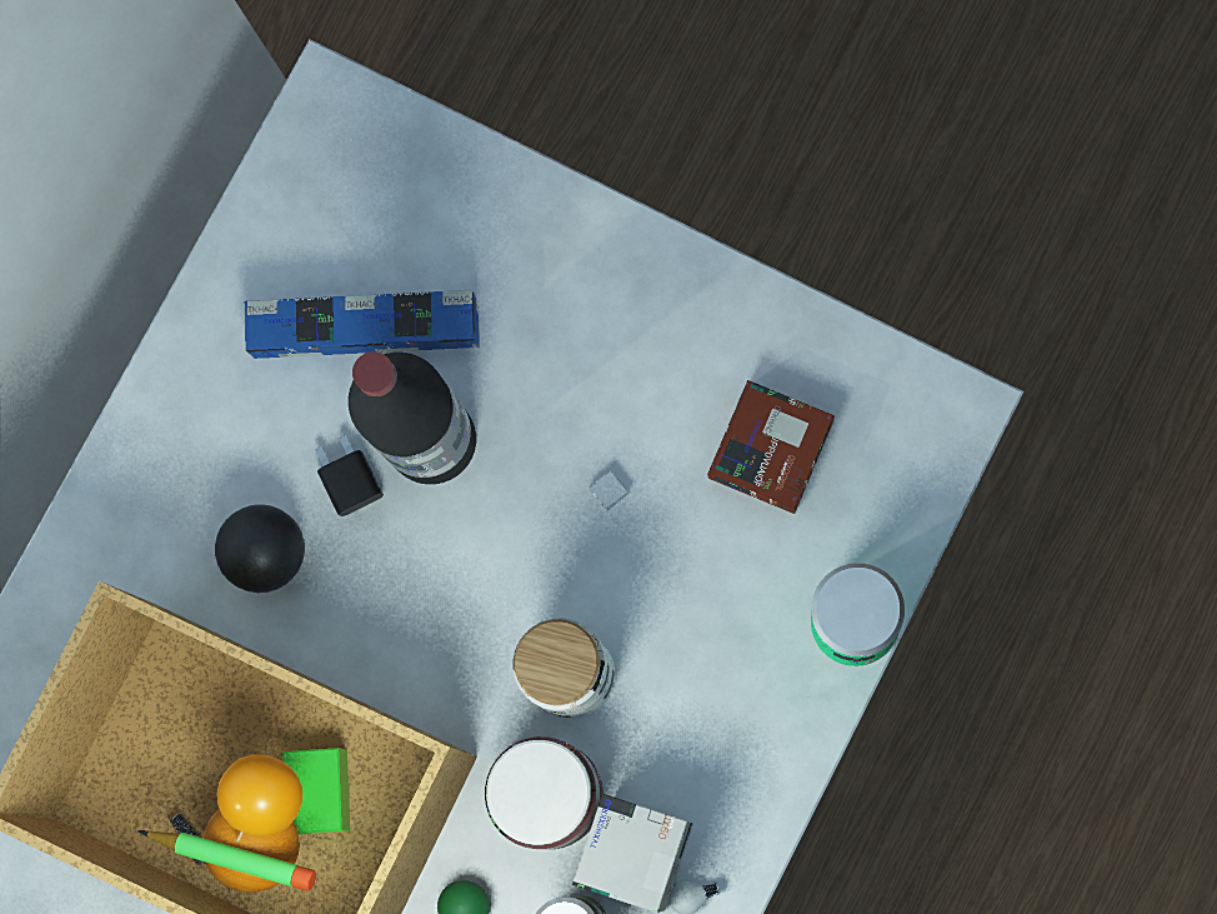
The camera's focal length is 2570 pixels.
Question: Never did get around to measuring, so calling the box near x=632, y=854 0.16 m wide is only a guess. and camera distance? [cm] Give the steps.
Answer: Real span ≈ 7.4 cm
Edge pixels: (587, 839), (677, 869)
Span in the image = √((677 − 587)² + (869 − 839)²) = 95 px
Distance = focal length × real span / span in the image = 2570 × 7.4 / 95 = 200.2 cm
